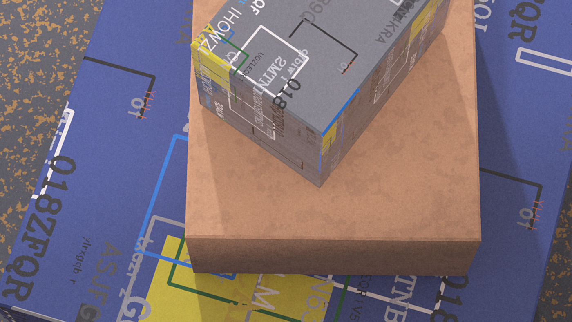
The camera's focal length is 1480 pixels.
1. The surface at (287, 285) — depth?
0.476 m
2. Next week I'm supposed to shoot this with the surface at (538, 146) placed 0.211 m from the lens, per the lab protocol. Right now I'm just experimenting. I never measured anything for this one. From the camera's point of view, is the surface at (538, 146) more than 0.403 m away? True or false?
True
